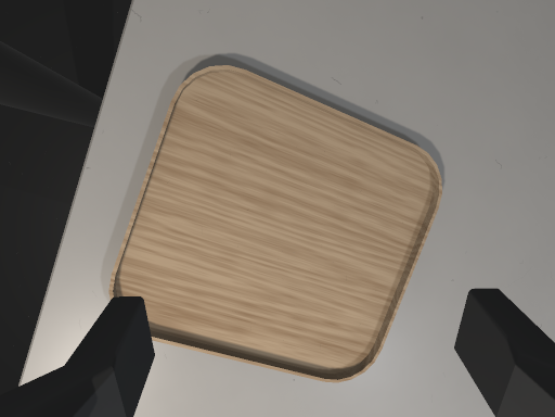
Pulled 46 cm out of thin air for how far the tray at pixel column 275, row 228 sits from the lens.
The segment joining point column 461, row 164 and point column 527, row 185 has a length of 8.4 cm.
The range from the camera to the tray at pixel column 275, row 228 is 33.9 cm.
